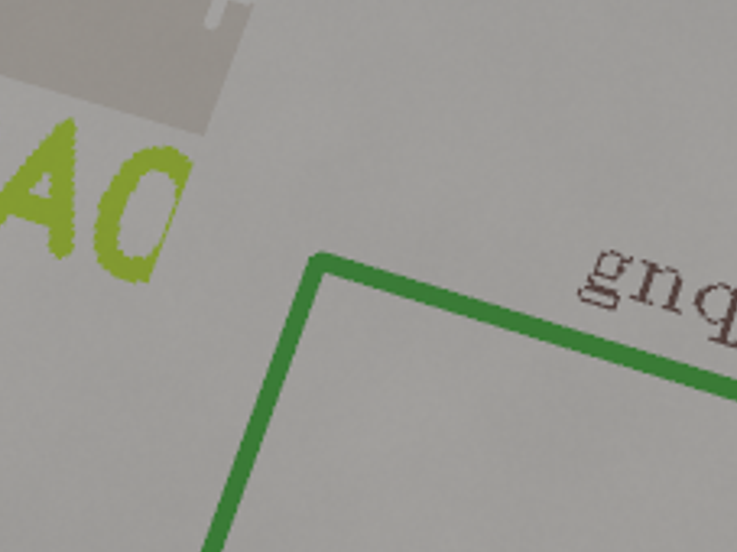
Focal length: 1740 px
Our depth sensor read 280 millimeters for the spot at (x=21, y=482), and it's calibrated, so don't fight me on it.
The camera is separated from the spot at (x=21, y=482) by 280 millimeters.
